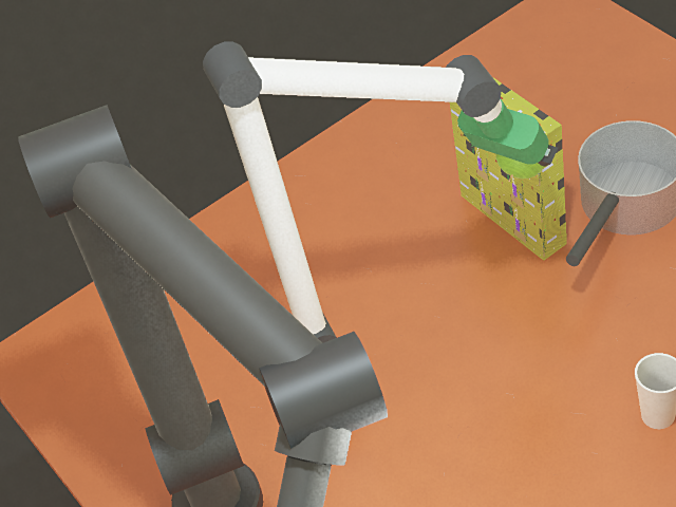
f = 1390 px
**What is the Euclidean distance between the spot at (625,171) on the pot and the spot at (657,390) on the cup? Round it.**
0.5 m

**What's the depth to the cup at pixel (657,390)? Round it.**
2 m

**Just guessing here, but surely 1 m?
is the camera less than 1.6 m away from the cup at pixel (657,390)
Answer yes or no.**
No

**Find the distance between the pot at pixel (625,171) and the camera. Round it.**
2.4 m

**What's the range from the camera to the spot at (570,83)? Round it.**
2.5 m

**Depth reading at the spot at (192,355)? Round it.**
2.2 m

